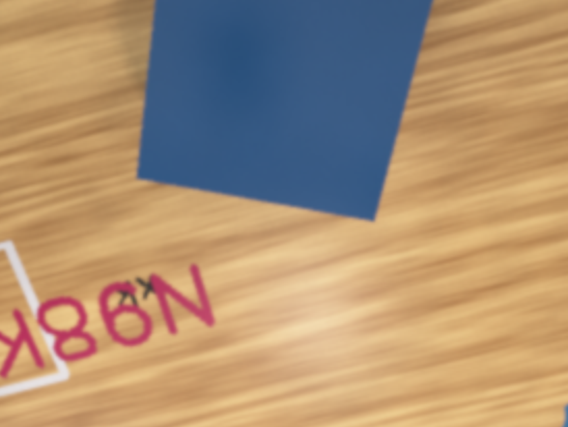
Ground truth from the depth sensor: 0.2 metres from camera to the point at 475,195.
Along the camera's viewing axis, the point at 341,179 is 0.138 metres out.
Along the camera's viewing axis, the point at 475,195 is 0.2 metres out.
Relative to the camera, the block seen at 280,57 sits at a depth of 0.131 metres.
